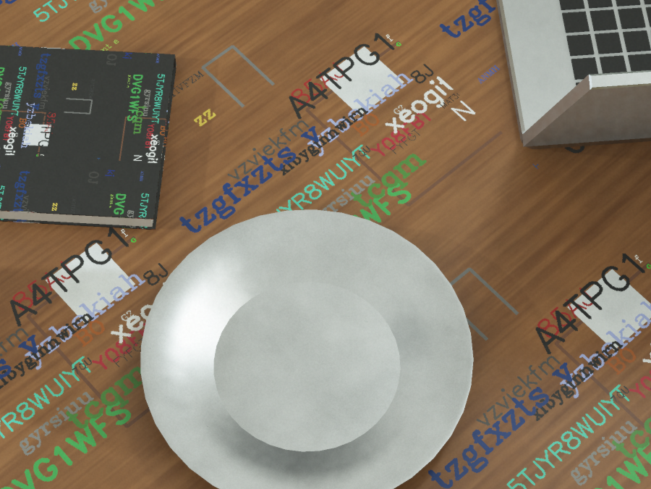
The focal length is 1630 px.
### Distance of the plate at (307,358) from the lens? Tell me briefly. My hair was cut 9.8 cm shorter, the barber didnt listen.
Close to 97.8 cm.

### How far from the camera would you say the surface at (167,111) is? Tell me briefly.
Its depth is about 105.3 cm.

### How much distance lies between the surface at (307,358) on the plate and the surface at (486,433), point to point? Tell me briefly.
Just about 11.6 cm.

